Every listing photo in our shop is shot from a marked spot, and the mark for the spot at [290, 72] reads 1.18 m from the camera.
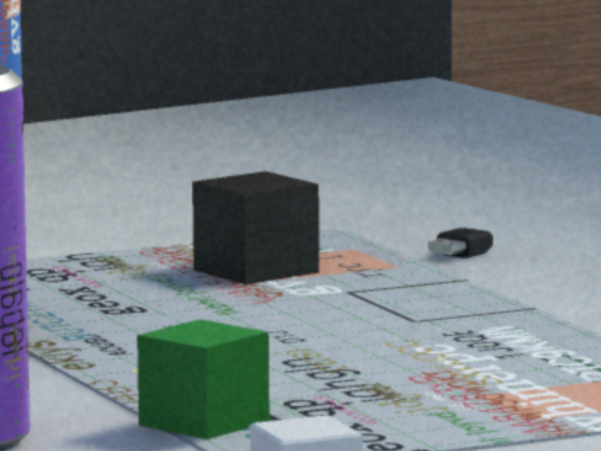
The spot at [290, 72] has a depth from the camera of 1.18 m.
